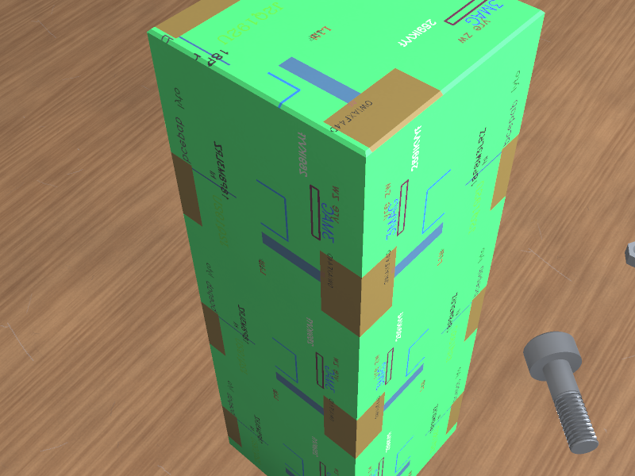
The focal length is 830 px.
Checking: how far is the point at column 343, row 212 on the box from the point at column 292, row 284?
roughly 0.044 m
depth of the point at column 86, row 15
roughly 0.569 m
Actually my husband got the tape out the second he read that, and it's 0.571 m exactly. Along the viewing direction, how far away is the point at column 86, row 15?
0.571 m
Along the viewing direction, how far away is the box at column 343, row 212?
roughly 0.186 m
